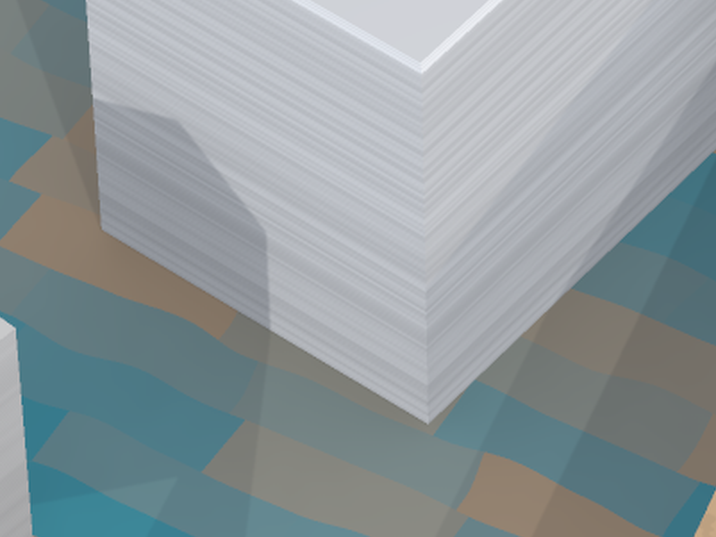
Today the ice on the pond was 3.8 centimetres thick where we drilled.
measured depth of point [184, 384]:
79 centimetres
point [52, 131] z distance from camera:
81.6 centimetres
